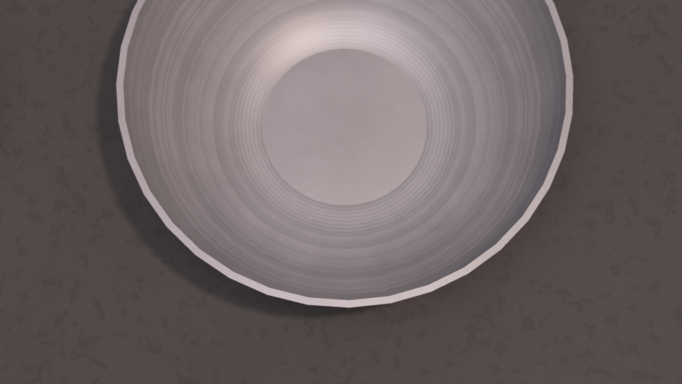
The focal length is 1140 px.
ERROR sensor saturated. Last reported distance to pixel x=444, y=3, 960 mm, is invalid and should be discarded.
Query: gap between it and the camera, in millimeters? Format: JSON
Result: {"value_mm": 550}
